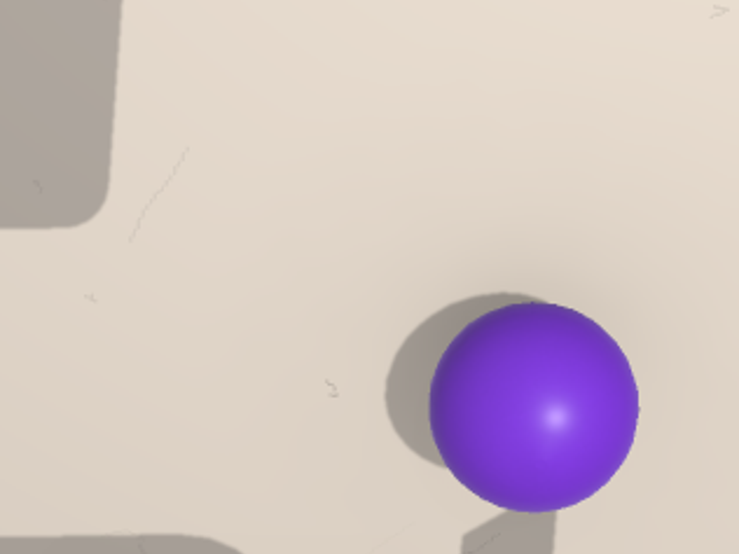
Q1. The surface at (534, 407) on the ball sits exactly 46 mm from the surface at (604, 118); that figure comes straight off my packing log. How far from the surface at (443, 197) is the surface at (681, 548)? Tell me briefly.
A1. Straight line: 80 mm.

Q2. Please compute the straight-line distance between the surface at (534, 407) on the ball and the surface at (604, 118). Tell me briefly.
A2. It comes to 46 mm.

